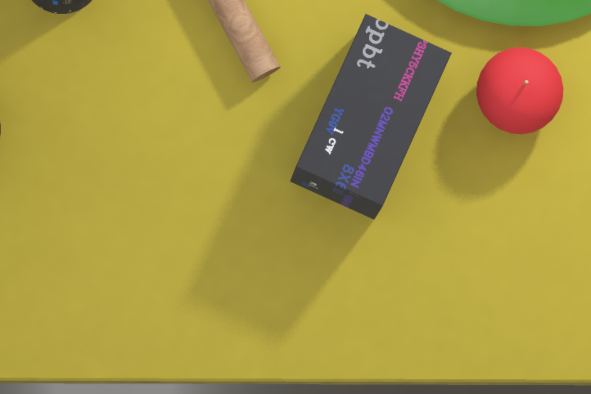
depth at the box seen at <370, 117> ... 7.8 feet
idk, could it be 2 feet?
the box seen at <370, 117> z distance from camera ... 7.8 feet
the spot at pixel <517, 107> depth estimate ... 7.9 feet
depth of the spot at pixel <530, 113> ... 7.9 feet
